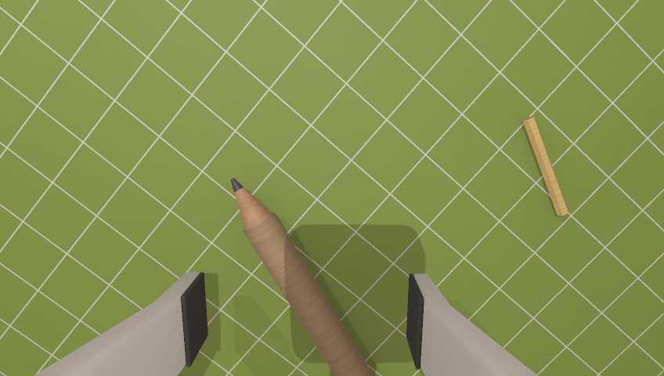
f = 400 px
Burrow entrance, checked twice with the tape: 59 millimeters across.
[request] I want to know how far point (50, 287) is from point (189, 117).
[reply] 86 millimeters
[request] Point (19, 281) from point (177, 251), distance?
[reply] 62 millimeters
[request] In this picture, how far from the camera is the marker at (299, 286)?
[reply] 144 millimeters
